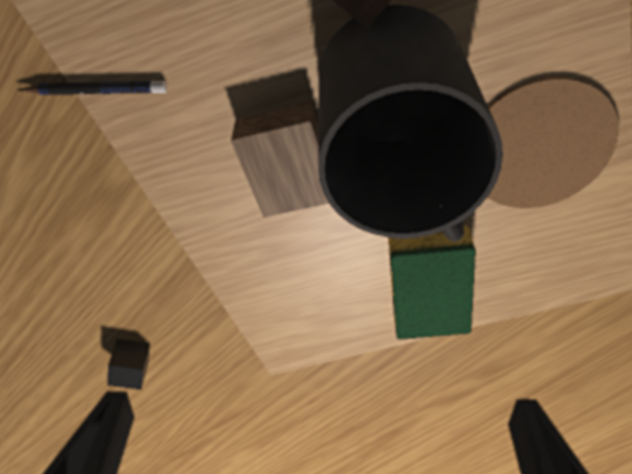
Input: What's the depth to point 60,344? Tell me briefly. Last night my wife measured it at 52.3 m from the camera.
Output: Roughly 52.3 cm. The 52.3 m figure must have the wrong number or unit.
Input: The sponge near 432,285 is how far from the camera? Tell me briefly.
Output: It's about 43.6 cm away.
